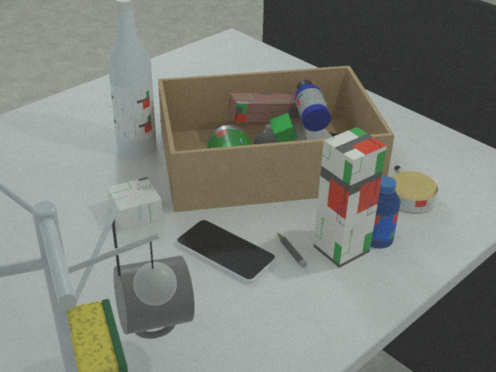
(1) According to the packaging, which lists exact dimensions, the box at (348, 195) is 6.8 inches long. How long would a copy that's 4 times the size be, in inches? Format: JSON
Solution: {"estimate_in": 27.2}
